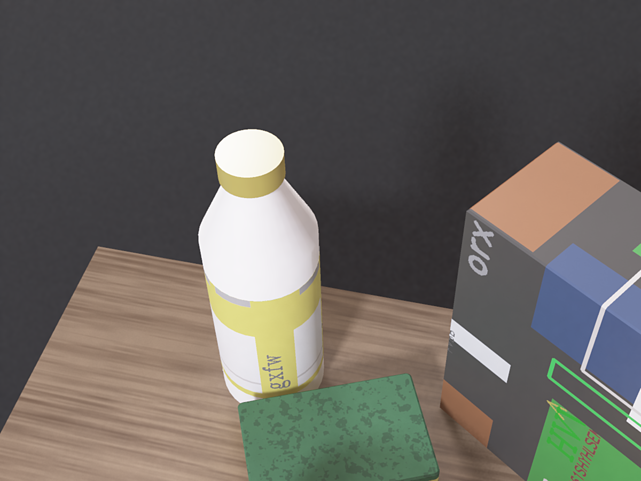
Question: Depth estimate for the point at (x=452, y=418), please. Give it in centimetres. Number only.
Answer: 51.2

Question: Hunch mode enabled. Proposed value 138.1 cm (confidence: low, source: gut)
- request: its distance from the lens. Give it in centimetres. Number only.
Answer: 51.2

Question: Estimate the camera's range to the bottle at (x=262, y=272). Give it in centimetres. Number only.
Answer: 42.7

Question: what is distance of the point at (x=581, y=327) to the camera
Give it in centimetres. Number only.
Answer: 37.8

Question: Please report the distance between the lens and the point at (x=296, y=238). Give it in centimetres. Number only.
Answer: 42.9

